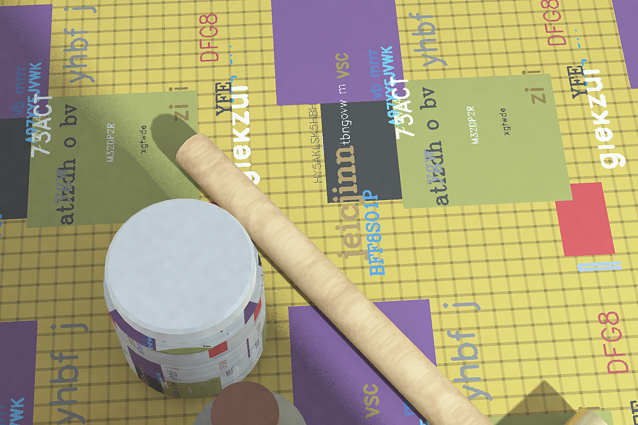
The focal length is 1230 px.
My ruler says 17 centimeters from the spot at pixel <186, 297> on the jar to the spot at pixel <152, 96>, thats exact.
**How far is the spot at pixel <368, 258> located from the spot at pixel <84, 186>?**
It comes to 14.6 centimeters.

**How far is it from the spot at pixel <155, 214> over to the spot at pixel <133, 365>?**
7.4 centimeters

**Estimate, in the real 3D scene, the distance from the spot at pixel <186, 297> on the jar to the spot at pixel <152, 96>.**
17 centimeters

